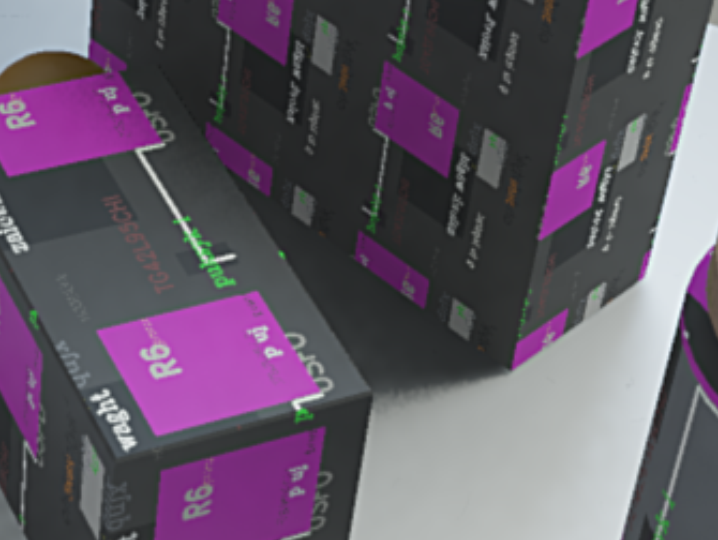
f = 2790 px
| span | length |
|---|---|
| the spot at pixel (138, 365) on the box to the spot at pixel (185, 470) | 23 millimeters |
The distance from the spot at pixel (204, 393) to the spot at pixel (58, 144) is 76 millimeters.
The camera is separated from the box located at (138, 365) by 531 millimeters.
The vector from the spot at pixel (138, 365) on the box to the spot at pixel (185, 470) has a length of 23 millimeters.
